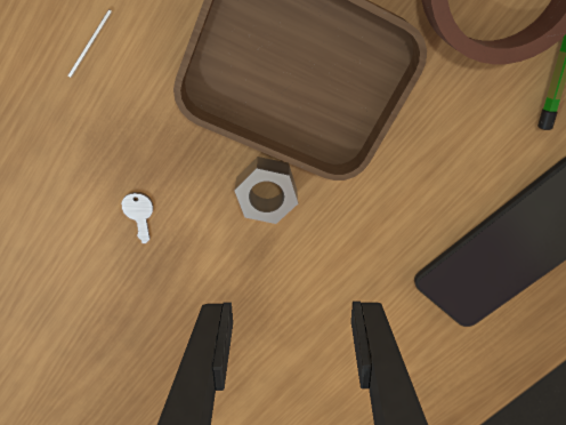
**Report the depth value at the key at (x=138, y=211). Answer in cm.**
It's roughly 37.3 cm from the lens.

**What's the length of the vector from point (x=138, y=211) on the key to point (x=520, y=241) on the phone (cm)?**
Just about 28.6 cm.

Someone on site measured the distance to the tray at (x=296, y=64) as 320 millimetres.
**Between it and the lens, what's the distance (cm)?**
You said it's 32 cm.

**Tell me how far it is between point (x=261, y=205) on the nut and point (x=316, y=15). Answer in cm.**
I get 13.1 cm.

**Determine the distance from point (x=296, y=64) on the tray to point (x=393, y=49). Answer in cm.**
Straight line: 6.1 cm.

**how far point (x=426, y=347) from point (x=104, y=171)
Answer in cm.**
Straight line: 30.1 cm.

